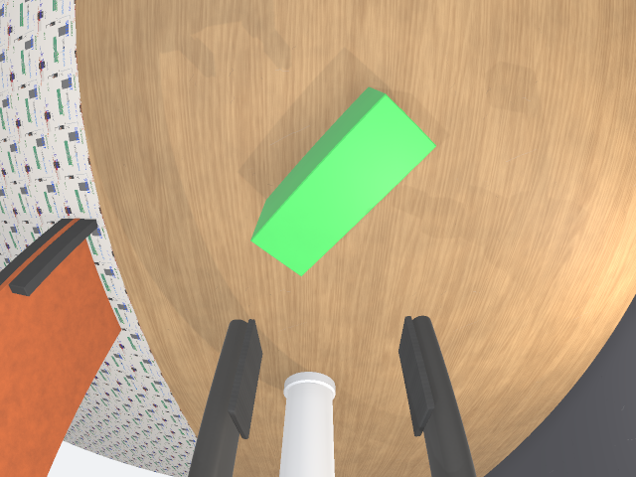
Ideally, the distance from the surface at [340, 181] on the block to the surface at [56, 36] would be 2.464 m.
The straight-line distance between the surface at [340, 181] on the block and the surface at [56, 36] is 1.627 m.
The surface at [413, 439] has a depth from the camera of 0.662 m.
